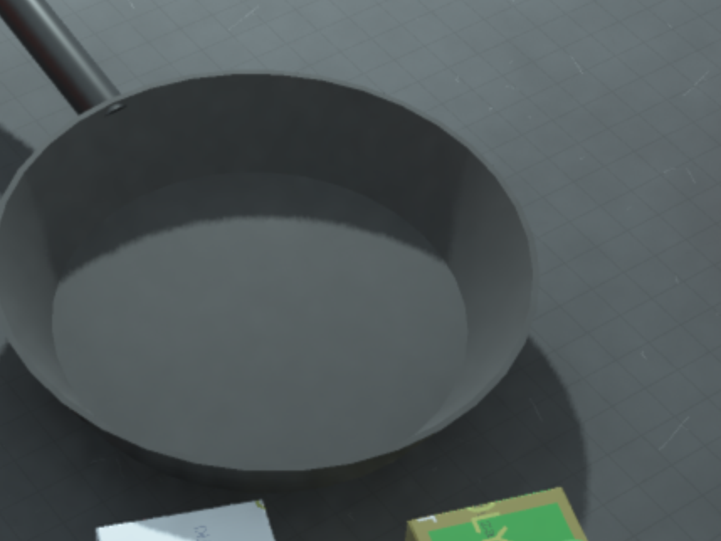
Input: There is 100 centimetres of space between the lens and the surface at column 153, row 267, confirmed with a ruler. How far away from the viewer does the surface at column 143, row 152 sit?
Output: 102.5 centimetres.
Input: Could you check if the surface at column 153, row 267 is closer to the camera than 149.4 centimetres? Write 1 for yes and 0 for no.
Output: 1
